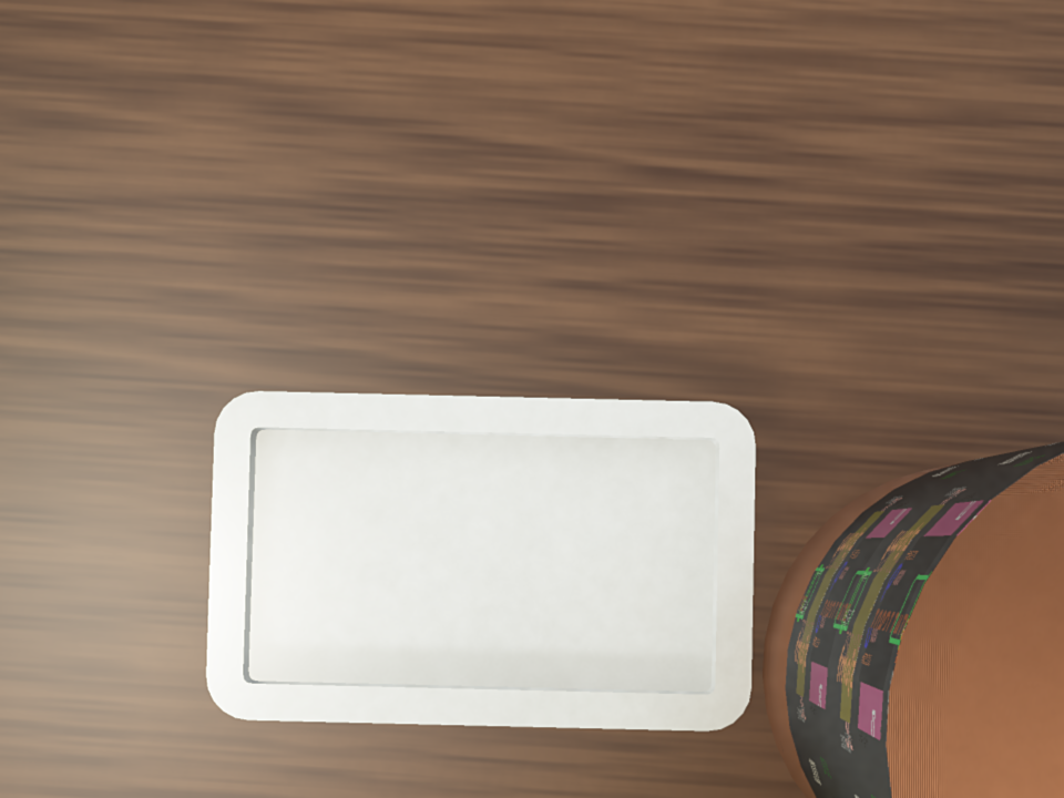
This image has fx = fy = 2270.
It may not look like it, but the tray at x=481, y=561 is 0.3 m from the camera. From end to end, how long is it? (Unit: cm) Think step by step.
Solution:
Distance from the camera = 30.0 cm (as stated)
Edges: (210, 554), (752, 567)
Size in pixels = √((752 - 210)² + (567 - 554)²) = 542 px
Actual size = distance from the camera × size in pixels / focal length = 30.0 × 542 / 2270 = 7.2 cm
